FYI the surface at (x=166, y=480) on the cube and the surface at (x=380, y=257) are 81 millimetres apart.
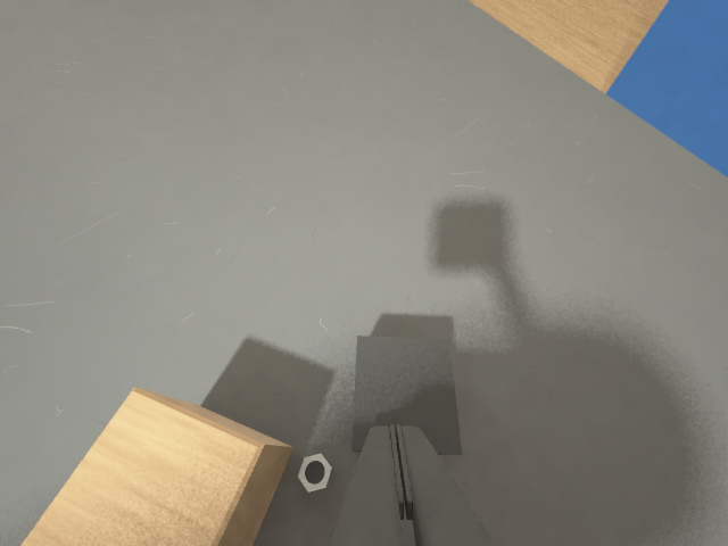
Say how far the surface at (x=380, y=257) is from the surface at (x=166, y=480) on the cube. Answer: 81 millimetres
